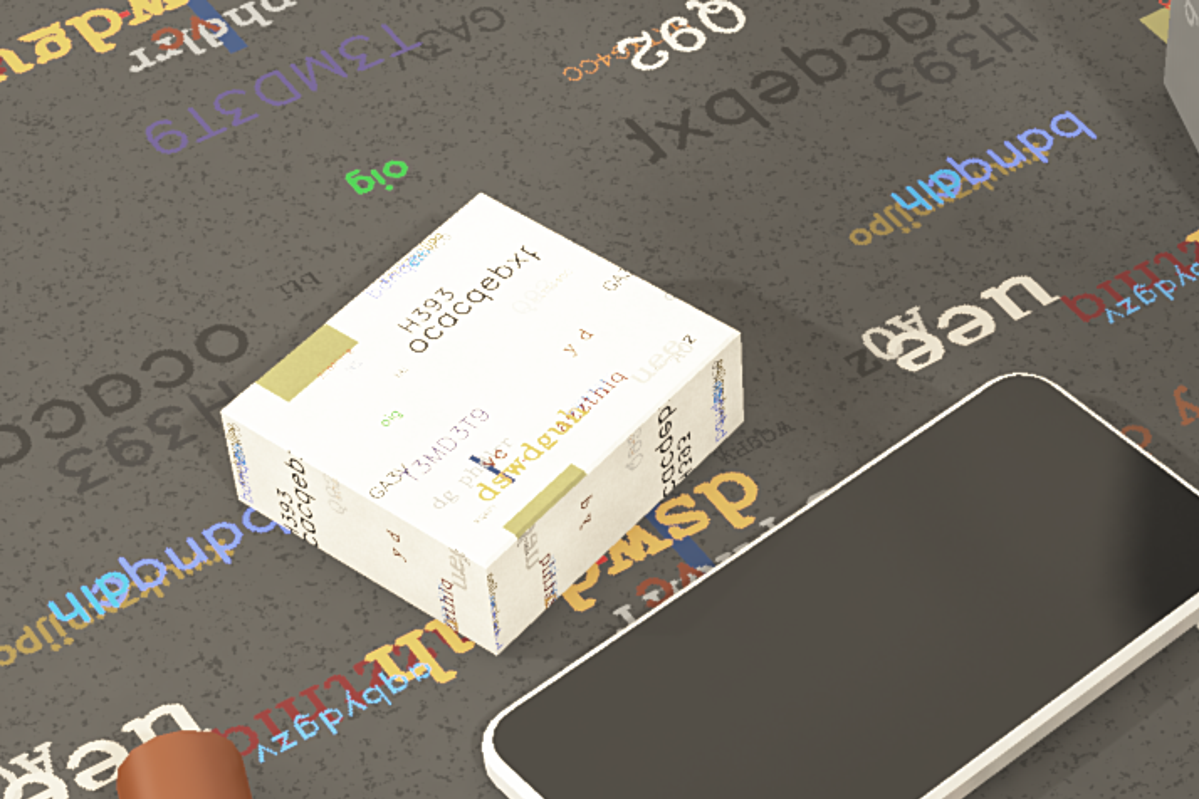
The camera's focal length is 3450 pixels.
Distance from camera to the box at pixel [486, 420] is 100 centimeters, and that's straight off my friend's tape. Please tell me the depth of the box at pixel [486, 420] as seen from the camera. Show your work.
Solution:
Distance from the camera = 100.0 cm (as stated)
There's nothing to calculate: the depth is 100.0 cm.
